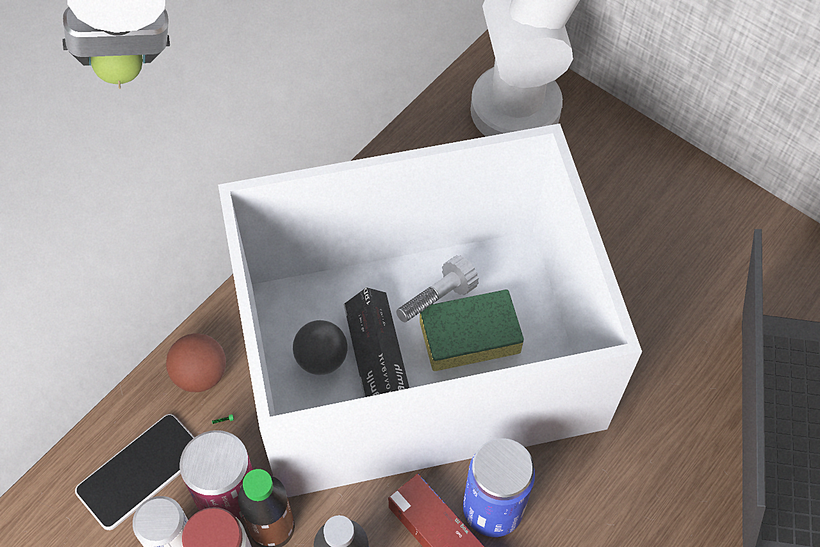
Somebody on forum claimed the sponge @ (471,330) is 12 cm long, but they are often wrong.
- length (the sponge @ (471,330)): 11.8 cm
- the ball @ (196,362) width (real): 6.9 cm
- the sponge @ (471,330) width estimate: 8.1 cm
